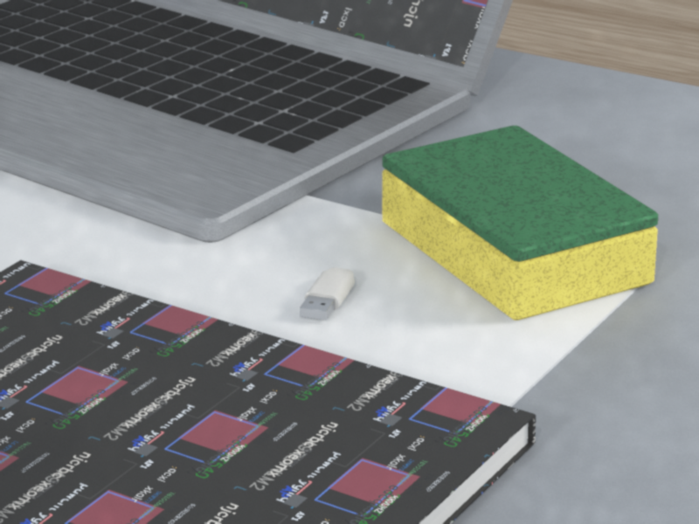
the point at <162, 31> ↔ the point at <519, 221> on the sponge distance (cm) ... 34
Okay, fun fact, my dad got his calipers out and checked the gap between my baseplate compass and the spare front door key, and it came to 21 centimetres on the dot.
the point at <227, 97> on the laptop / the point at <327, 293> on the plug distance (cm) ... 21
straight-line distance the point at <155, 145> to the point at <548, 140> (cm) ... 20
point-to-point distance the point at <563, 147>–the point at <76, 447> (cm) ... 37
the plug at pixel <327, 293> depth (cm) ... 93
